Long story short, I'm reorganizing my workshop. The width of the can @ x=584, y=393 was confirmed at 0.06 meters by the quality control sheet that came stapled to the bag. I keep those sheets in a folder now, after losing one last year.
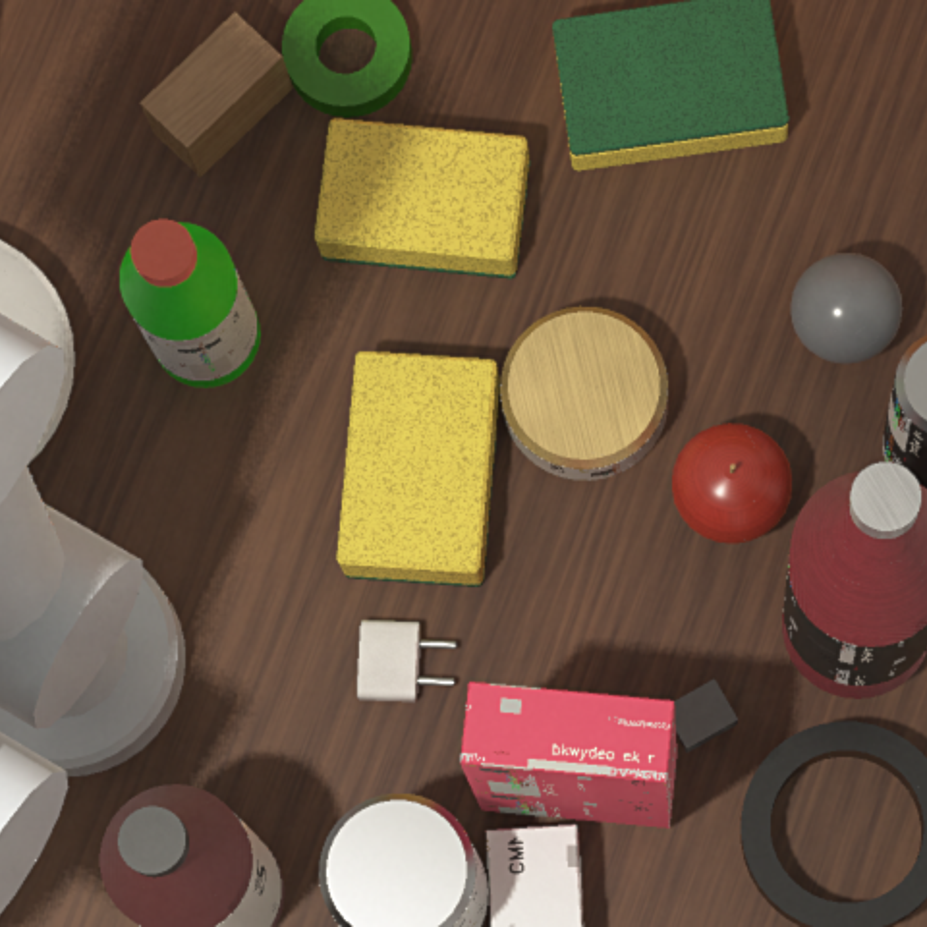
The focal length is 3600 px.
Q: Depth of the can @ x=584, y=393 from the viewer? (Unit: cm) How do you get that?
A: Actual size ≈ 6.0 cm (given)
Opposite edges: (501, 393), (667, 393)
Size in pixels = 667 - 501 = 166 px
Distance from the camera = focal length × actual size / size in pixels = 3600 × 6.0 / 166 = 130.1 cm
